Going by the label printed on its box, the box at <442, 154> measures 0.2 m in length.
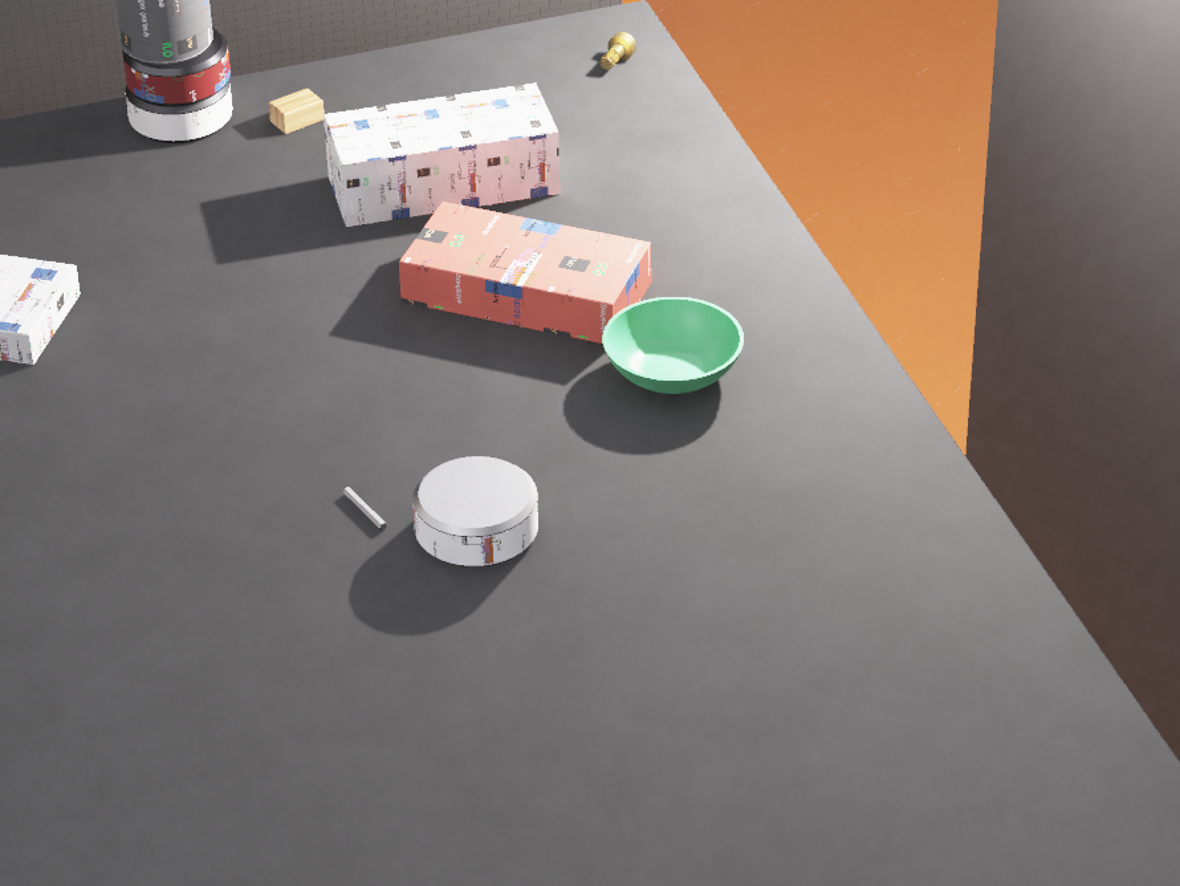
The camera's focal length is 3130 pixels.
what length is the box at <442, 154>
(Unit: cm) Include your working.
Physical size ≈ 20.0 cm (as stated)
Answer: 20.0 cm
